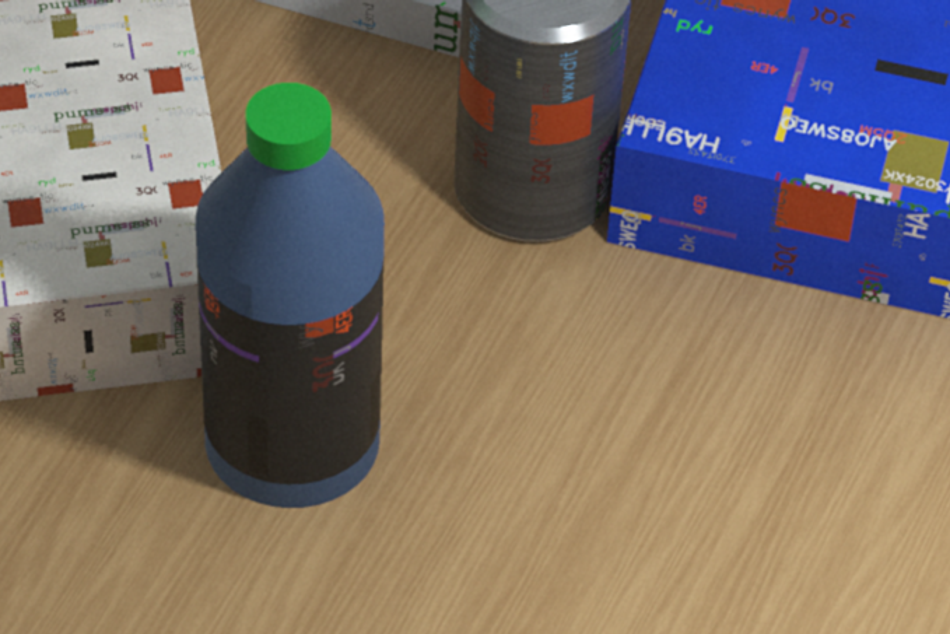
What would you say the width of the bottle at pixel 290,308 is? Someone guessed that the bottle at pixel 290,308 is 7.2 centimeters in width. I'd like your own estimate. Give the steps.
Distance from the camera ≈ 119.4 cm
Opposite edges: (199, 295), (382, 295)
Apparent span = 382 - 199 = 183 px
Focal length ≈ 3290 px
True span = distance from the camera × apparent span / focal length = 119.4 × 183 / 3290 = 6.6 cm
